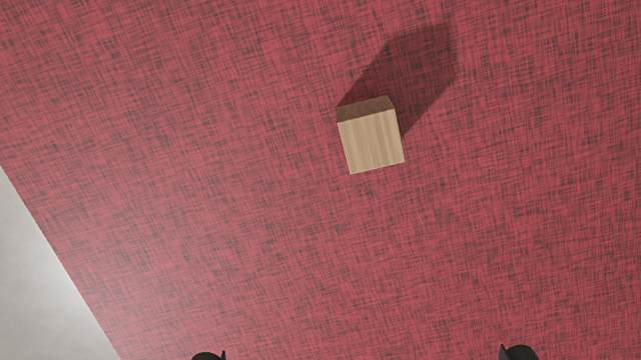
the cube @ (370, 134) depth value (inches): 11
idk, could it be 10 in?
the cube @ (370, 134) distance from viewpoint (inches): 11
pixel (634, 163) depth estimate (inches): 13
